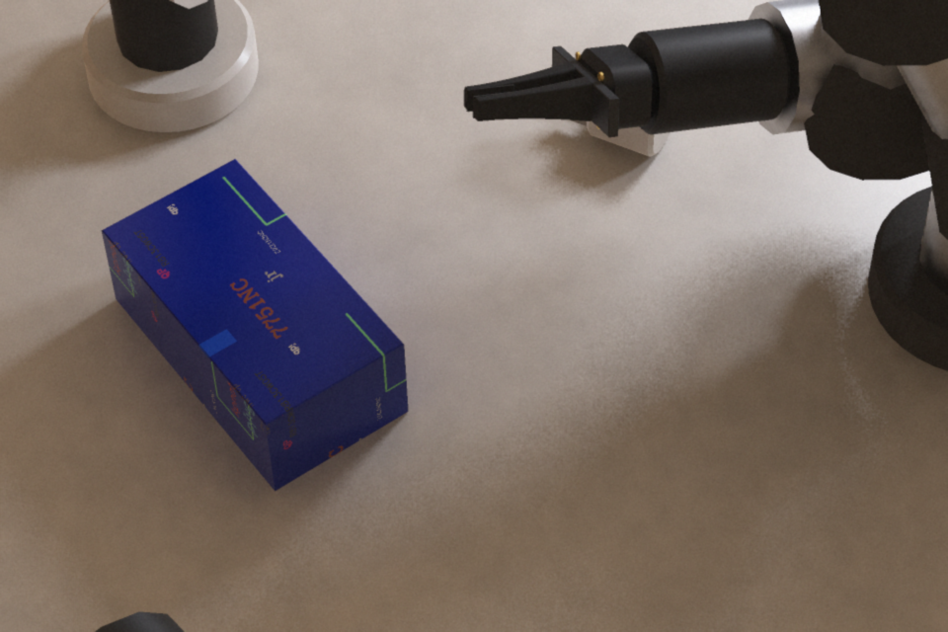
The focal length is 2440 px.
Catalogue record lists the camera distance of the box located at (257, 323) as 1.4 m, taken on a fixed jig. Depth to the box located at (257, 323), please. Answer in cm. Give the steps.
Depth ≈ 140.0 cm (from the question)
There's nothing to calculate: the depth is 140.0 cm.
